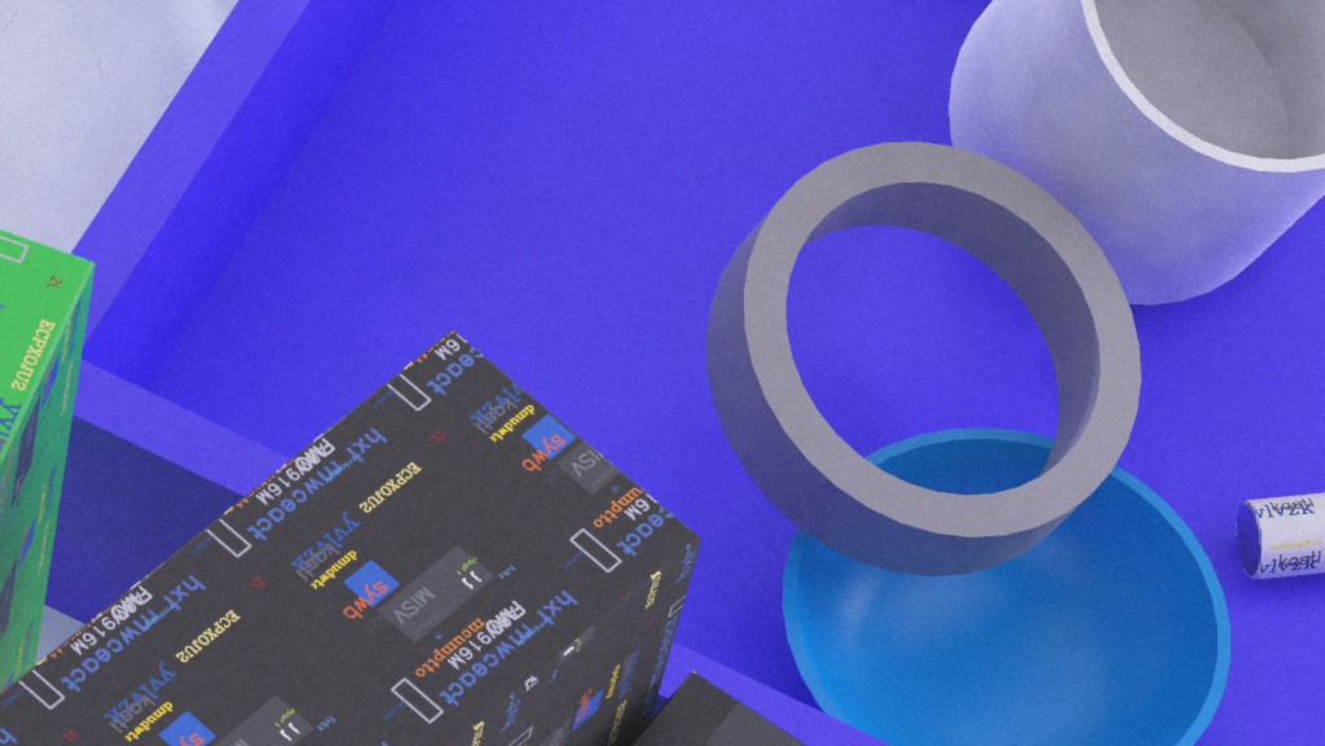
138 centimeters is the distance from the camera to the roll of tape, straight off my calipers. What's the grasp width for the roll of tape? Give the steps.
Depth ≈ 138.0 cm (from the question)
Edges: (766, 215), (1079, 504)
Apparent size = √((1079 - 766)² + (504 - 215)²) = 426 px
Focal length ≈ 7370 px
Actual size = depth × apparent size / focal length = 138.0 × 426 / 7370 = 8.0 cm
